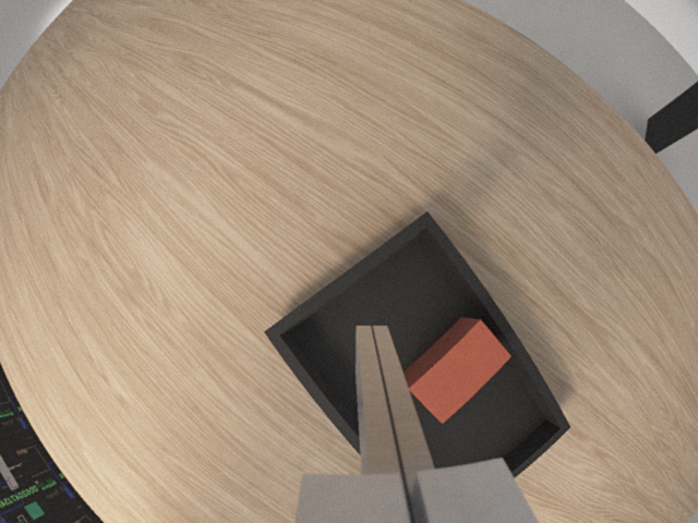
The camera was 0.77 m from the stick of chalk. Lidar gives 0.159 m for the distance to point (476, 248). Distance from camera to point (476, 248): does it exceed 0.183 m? no
